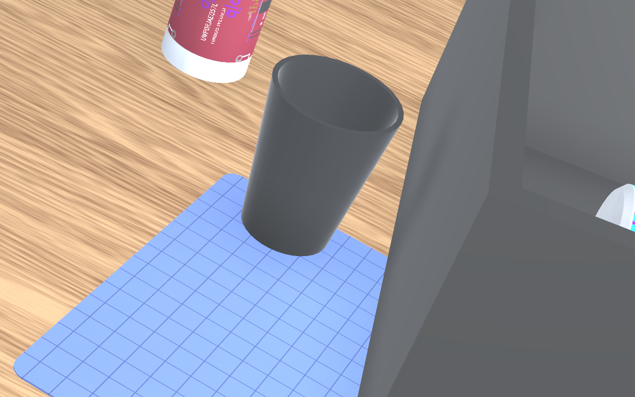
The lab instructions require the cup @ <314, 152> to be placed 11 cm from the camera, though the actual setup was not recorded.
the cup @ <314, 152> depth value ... 69 cm
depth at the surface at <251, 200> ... 73 cm
